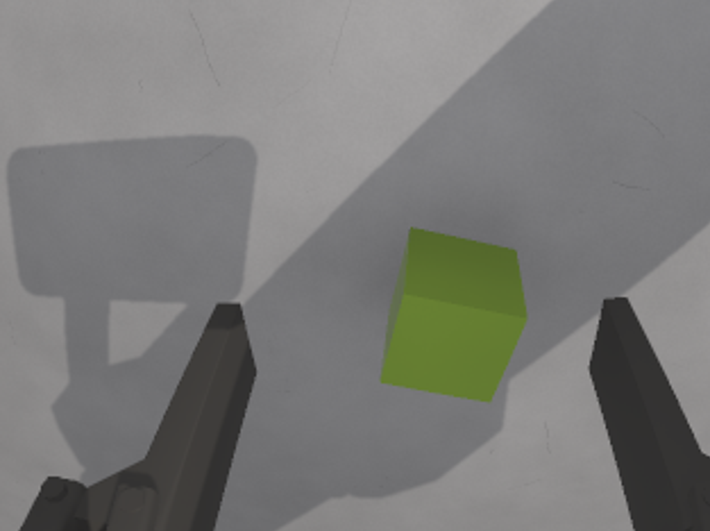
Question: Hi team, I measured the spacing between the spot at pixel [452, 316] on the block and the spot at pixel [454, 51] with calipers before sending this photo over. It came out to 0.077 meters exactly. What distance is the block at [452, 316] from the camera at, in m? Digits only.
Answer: 0.171

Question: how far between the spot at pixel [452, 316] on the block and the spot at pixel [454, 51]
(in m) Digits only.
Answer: 0.077

